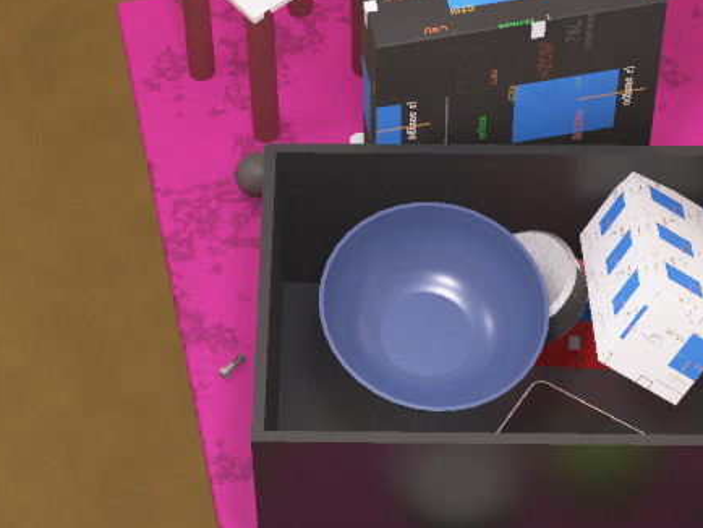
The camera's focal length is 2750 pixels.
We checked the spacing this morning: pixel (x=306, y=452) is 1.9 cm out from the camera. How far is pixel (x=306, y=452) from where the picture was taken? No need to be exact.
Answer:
That 1.9 cm doesn't fit this picture. I'd estimate 1.9 metres.
